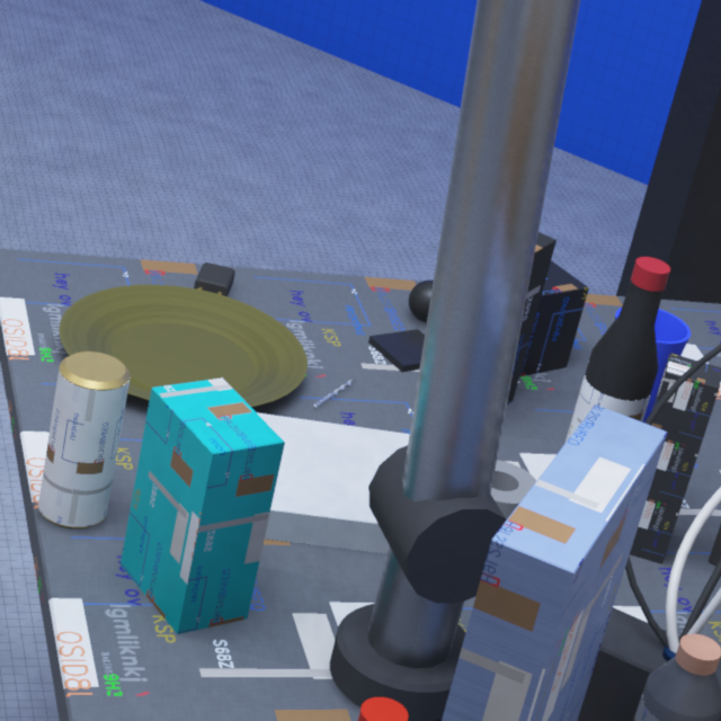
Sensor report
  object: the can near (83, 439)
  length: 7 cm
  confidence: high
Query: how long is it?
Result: Based on your figure, 7 cm.
